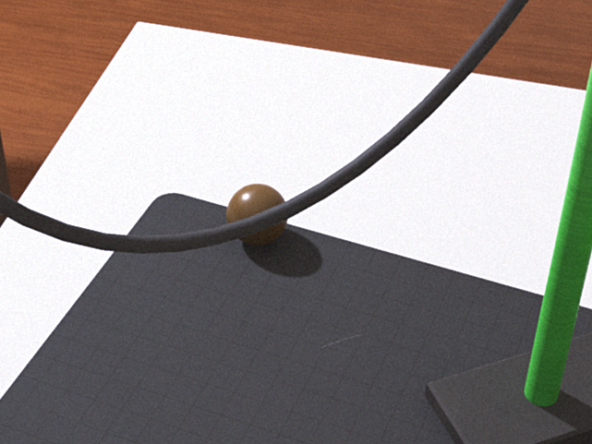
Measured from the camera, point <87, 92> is 207 cm away.
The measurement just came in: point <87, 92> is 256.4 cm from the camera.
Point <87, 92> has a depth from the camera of 256.4 cm.
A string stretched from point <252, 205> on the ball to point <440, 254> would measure 16.9 cm.
